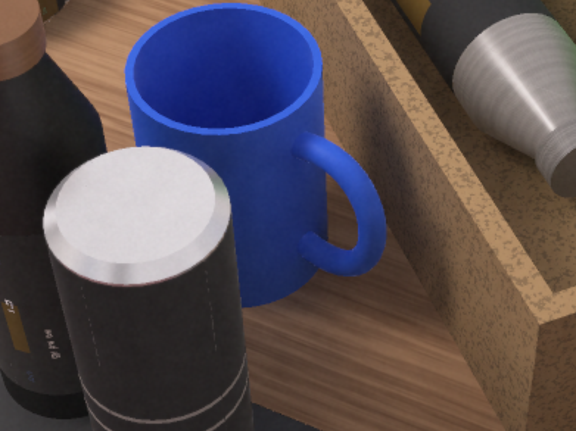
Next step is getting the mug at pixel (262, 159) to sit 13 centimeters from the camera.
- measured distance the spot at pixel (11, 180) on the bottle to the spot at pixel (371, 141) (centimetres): 18
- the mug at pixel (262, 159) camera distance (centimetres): 50
